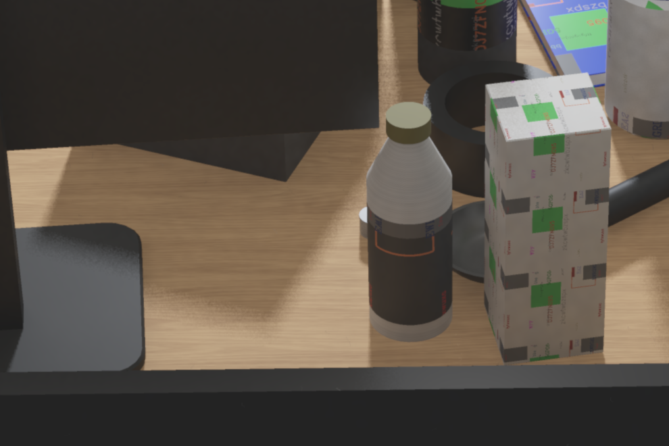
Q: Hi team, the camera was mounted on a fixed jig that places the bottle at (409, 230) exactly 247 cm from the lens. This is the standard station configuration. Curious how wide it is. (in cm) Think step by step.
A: Depth ≈ 247.0 cm (from the question)
Opposite edges: (367, 222), (452, 221)
Span in pixels = √((452 − 367)² + (222 − 221)²) = 85 px
Focal length ≈ 3070 px
Real span = depth × span in pixels / focal length = 247.0 × 85 / 3070 = 6.8 cm
